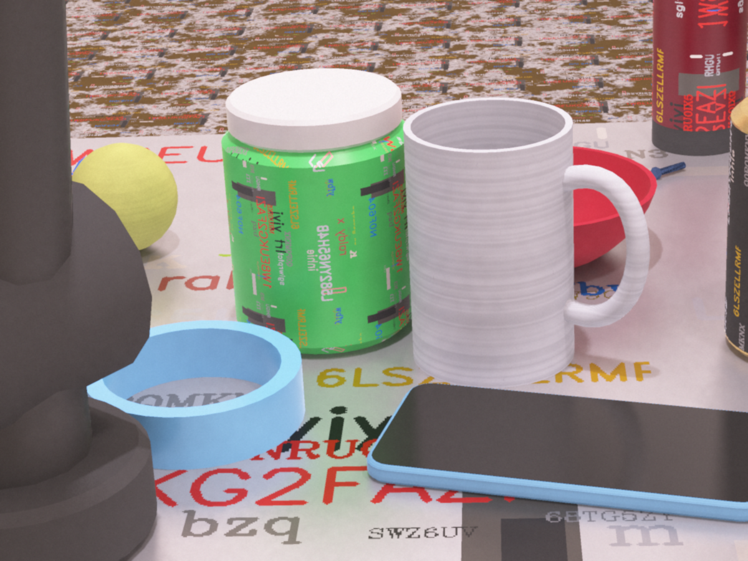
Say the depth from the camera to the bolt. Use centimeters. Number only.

103.7

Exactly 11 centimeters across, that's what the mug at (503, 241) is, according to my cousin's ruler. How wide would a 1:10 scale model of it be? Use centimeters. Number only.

1.1

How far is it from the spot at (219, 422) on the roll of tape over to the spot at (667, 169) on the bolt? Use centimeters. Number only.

40.5

